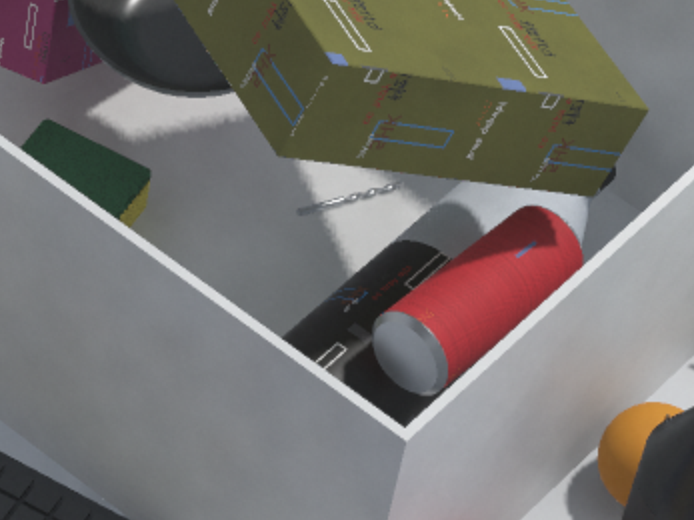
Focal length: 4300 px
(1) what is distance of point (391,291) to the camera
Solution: 2.43 m
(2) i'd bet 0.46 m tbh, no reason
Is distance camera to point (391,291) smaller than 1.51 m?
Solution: No
